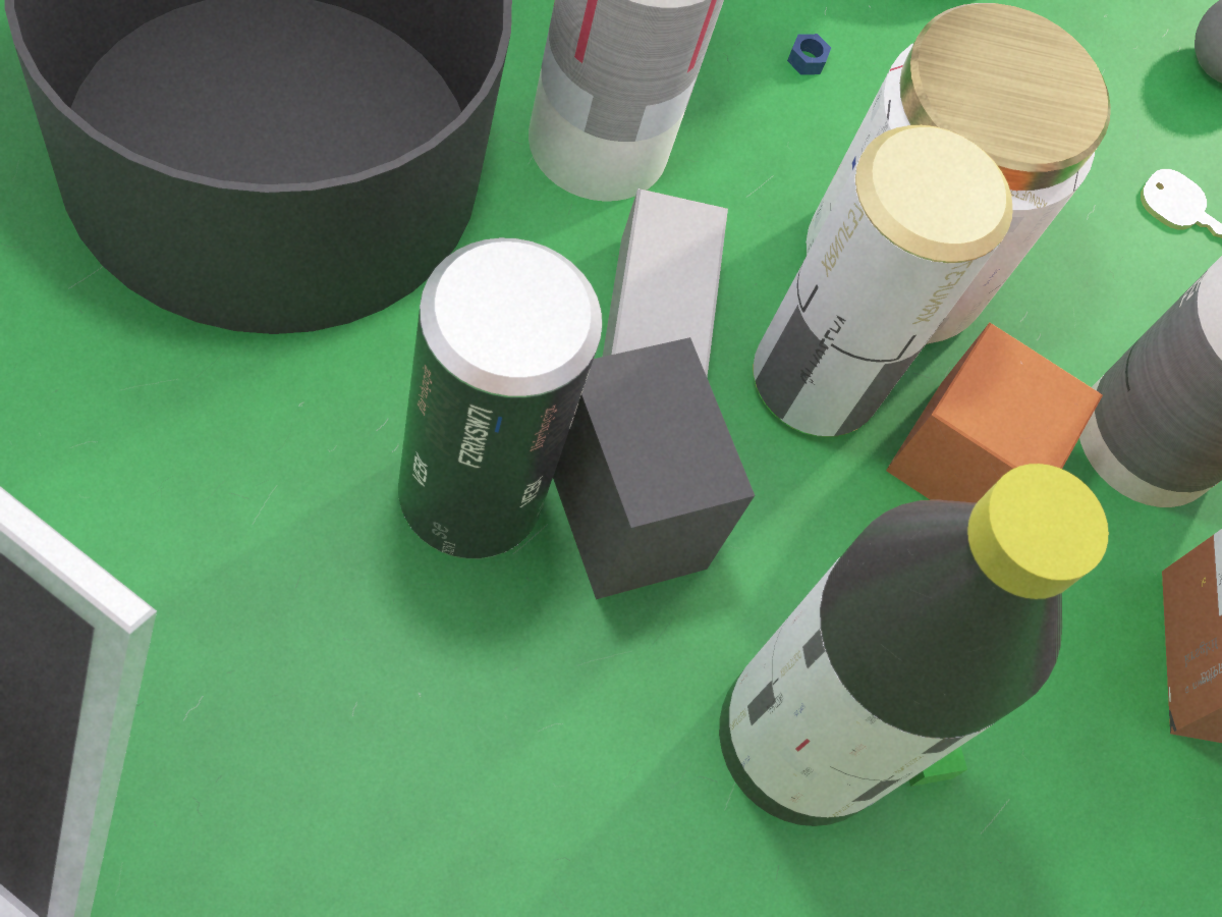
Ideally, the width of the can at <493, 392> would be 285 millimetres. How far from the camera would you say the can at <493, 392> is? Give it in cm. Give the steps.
Physical span ≈ 5.1 cm
Edge pixels: (411, 372), (570, 425)
Span in pixels = √((570 - 411)² + (425 - 372)²) = 168 px
Focal length ≈ 1480 px
Depth = focal length × physical span / span in pixels = 1480 × 5.1 / 168 = 44.9 cm
